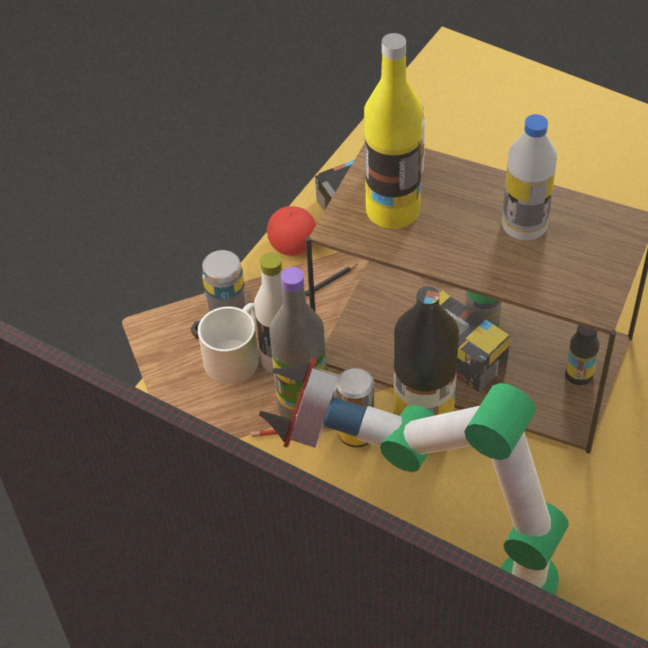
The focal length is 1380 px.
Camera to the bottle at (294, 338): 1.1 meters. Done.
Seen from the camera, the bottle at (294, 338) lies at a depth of 1.1 meters.
